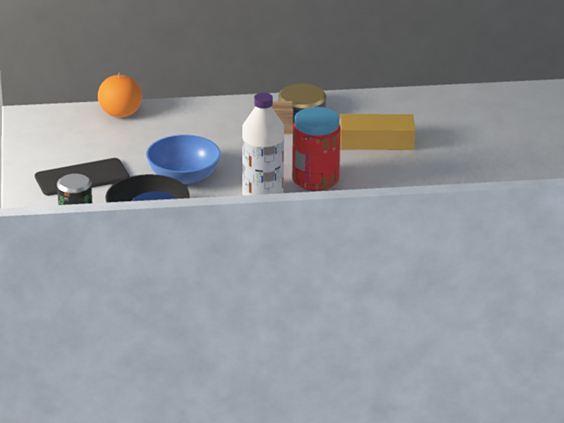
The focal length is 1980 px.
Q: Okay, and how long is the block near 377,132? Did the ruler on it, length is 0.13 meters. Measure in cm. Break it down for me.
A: Actual size = 13.0 cm (given)
So the length is 13.0 cm.
